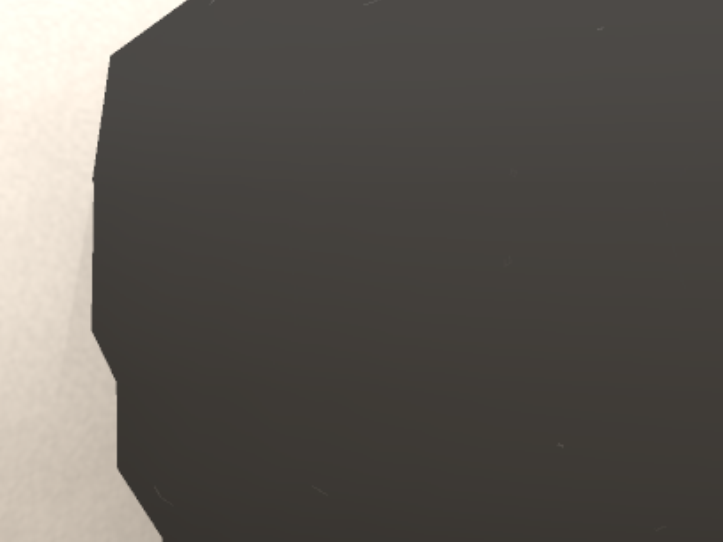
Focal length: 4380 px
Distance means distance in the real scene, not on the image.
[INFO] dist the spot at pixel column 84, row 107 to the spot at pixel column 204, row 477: 0.03 m.
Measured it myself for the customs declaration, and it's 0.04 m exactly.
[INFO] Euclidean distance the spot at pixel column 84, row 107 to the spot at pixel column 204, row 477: 0.04 m.
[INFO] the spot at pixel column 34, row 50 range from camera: 0.45 m.
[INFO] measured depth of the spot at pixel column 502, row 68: 0.43 m.
